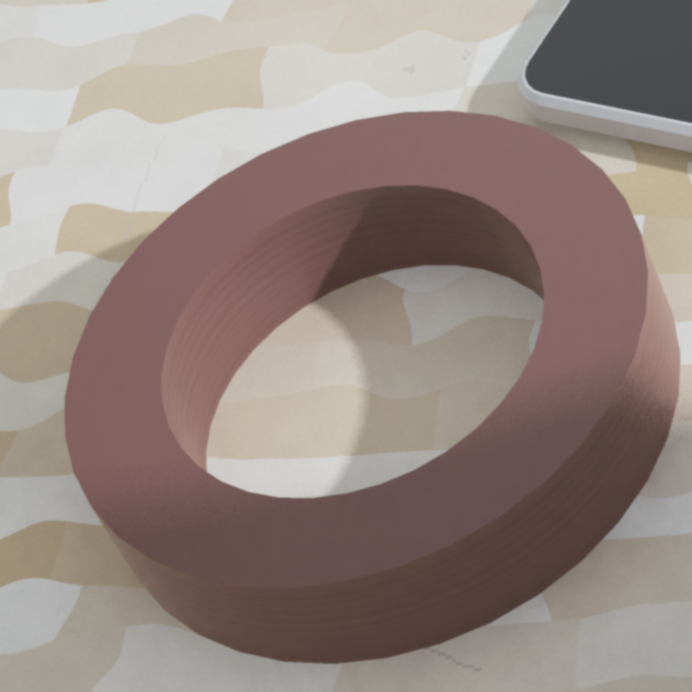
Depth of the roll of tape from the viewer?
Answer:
56.1 centimetres
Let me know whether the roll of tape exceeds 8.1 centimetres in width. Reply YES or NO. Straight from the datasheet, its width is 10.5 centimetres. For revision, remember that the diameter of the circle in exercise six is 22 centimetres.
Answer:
YES
